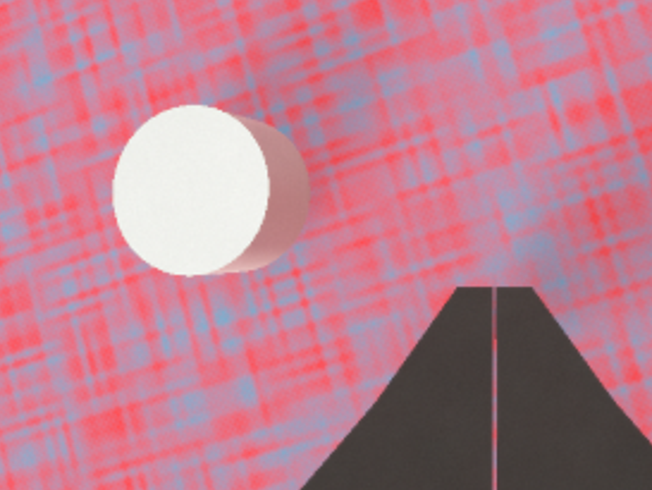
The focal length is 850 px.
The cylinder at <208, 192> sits 176 mm from the camera.
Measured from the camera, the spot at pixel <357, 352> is 186 mm away.
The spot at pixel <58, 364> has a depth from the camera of 214 mm.
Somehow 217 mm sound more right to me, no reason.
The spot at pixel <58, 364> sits 214 mm from the camera.
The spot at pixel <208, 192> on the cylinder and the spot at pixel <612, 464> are 99 mm apart.
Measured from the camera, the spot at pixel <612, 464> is 107 mm away.
